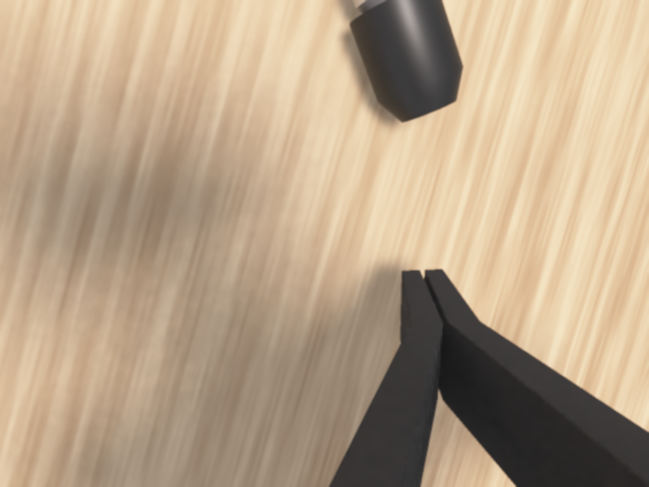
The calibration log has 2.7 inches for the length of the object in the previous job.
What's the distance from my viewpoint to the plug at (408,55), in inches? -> Somewhere near 4.3 inches.
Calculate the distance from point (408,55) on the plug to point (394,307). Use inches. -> Somewhere around 2.7 inches.
